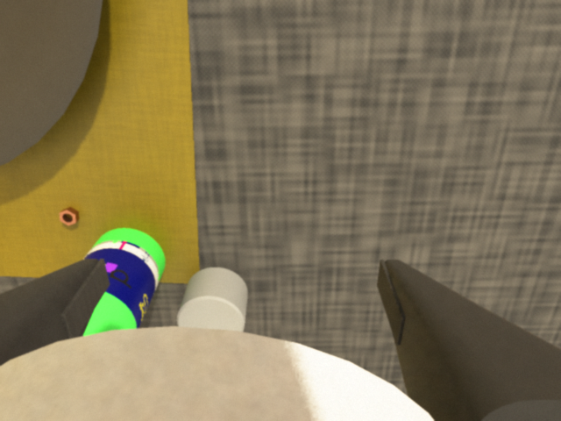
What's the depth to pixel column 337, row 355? 315mm
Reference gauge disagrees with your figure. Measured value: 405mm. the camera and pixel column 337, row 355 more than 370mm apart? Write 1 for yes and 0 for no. 1
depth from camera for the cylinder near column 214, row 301 319mm
